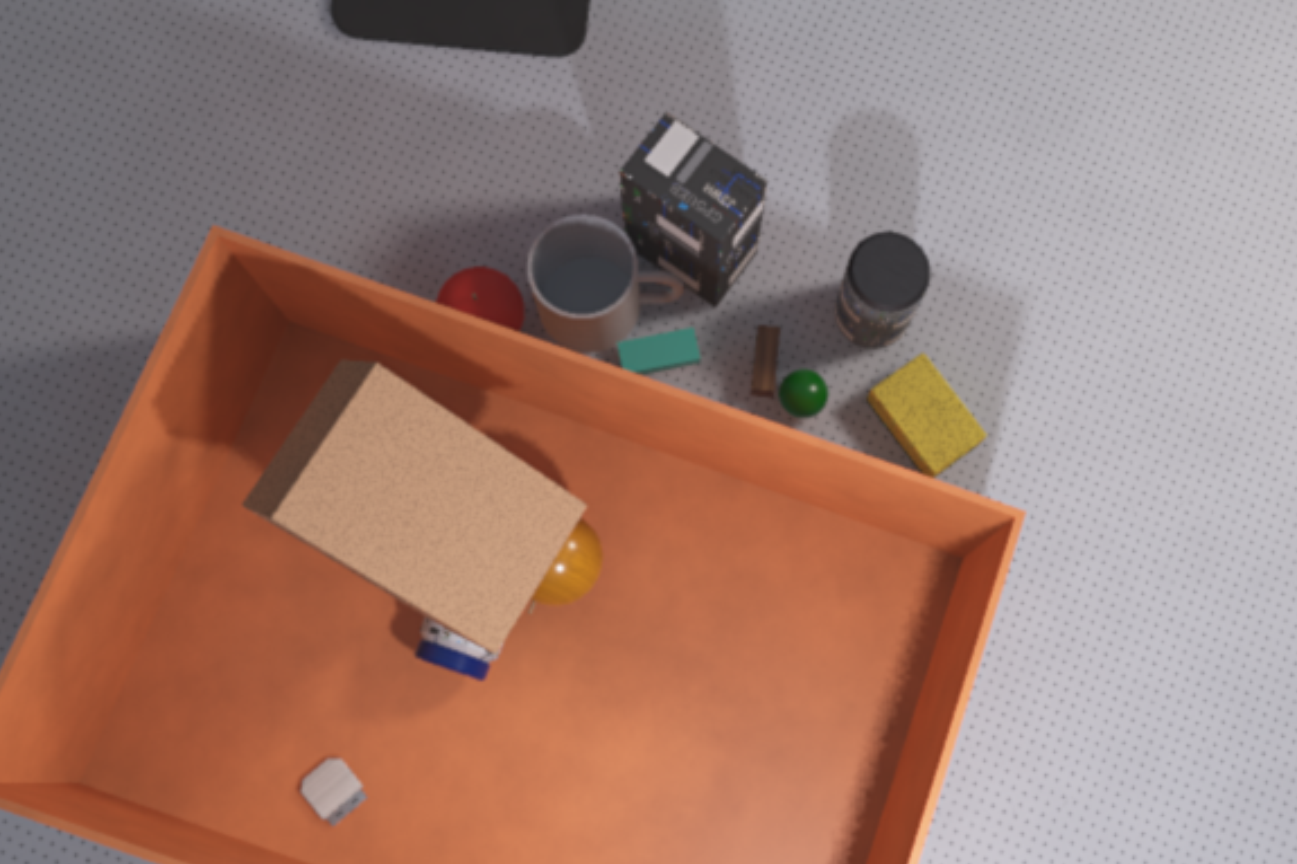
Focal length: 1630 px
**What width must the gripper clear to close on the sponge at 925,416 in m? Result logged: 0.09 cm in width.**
I think there's been a mix-up: it looks like 0.09 meters, not 0.09 cm.

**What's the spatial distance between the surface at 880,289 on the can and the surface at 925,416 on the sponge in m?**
0.13 meters

